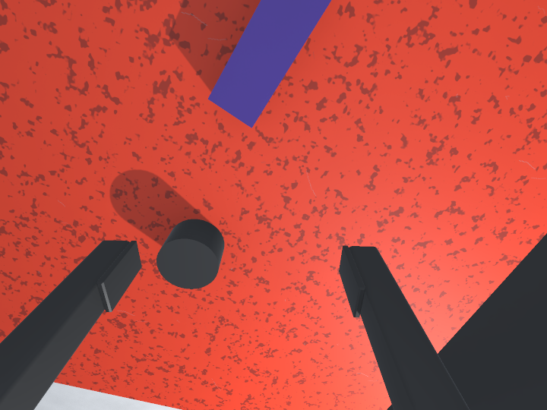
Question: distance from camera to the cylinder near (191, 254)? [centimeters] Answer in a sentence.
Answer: The camera is 19.7 cm from the cylinder near (191, 254).

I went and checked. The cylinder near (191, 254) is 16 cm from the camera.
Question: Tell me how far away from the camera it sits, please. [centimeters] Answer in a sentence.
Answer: You said it's 16 cm.

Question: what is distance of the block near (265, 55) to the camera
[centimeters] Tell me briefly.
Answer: Depth: 12.5 cm.

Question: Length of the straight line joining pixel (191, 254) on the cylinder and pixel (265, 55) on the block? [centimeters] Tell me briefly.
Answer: Straight line: 10.7 cm.

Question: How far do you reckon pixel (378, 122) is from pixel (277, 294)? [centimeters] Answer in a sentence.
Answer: I get 12.9 cm.

